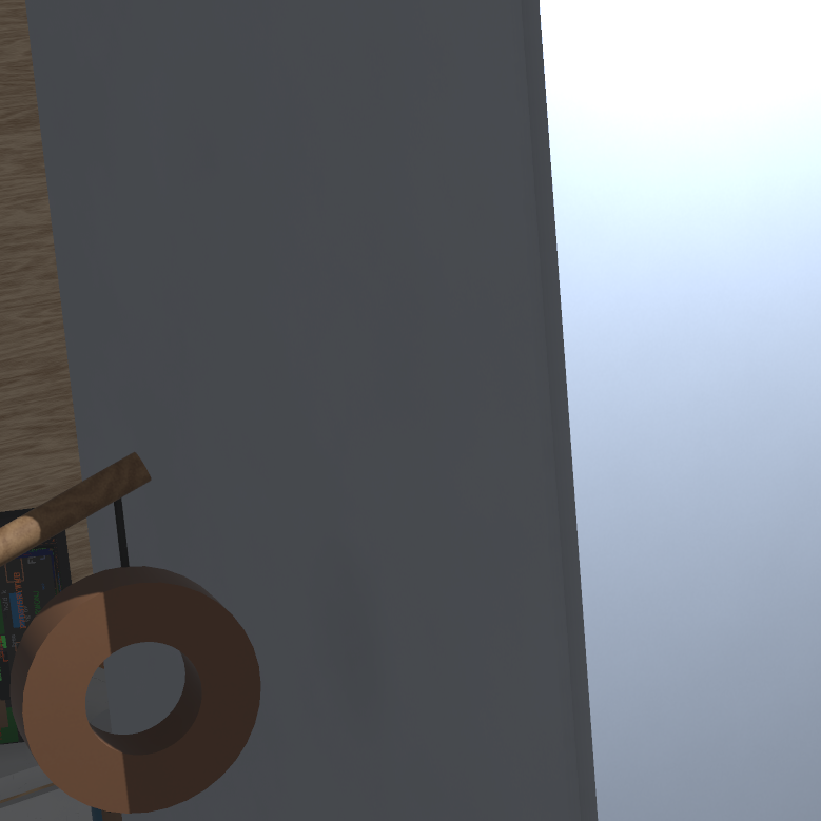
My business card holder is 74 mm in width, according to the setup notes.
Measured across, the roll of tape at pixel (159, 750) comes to 65 mm.
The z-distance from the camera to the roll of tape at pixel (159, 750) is 655 mm.
